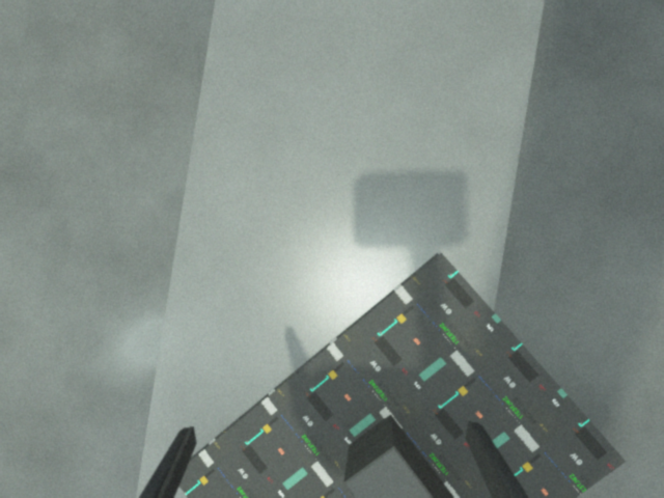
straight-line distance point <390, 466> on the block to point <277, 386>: 8 centimeters.
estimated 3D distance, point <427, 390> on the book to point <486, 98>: 17 centimeters.
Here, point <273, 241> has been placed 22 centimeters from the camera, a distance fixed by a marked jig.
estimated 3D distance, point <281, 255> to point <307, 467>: 13 centimeters.
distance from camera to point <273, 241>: 22 centimeters.
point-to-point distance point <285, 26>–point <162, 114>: 10 centimeters.
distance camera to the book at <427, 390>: 19 centimeters.
